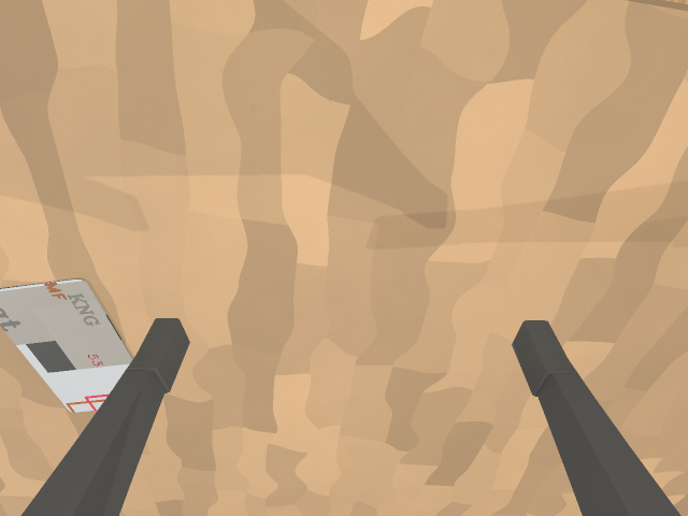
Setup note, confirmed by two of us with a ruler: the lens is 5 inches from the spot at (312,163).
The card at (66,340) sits 7 inches from the camera.
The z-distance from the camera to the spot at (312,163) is 5 inches.
